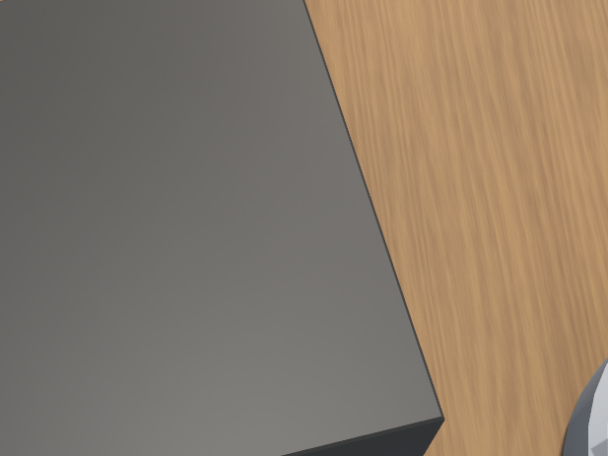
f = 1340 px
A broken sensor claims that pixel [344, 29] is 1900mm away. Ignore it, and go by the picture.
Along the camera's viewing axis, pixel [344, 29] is 455mm out.
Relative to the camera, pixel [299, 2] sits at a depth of 363mm.
